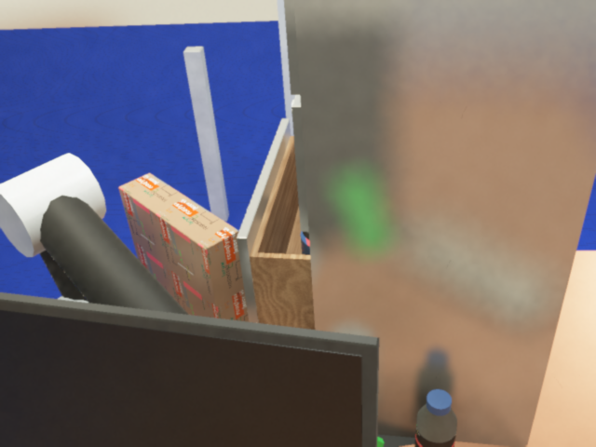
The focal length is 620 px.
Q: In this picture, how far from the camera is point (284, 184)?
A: Around 0.905 m
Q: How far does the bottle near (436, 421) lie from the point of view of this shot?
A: Around 0.764 m
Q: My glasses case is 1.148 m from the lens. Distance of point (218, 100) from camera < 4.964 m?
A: Yes
